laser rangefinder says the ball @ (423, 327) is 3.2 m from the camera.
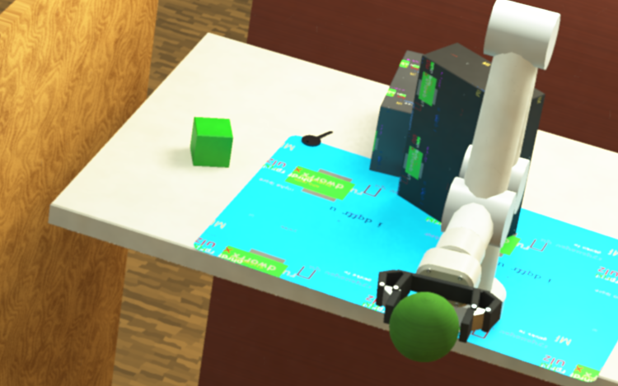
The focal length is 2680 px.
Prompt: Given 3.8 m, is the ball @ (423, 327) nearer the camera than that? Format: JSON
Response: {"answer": true}

